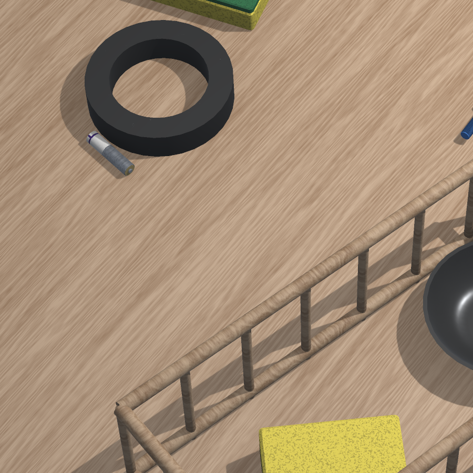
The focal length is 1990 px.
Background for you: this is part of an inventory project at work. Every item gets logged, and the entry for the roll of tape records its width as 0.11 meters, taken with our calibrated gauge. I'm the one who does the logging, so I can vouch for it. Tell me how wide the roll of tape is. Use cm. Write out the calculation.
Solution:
Real size = 11.0 cm (as stated)
There's nothing to calculate: the width is 11.0 cm.
